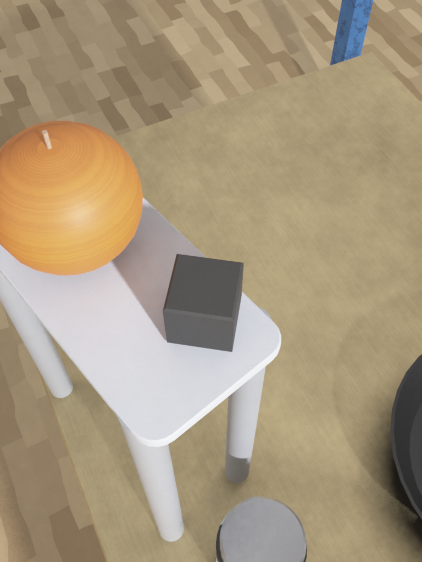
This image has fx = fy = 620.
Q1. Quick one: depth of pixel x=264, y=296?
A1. 0.673 metres

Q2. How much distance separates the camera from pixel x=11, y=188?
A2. 0.3 metres

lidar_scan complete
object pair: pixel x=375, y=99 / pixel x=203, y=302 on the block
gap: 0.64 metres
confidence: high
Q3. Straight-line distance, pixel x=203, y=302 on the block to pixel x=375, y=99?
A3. 0.64 metres

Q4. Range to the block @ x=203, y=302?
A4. 0.306 metres

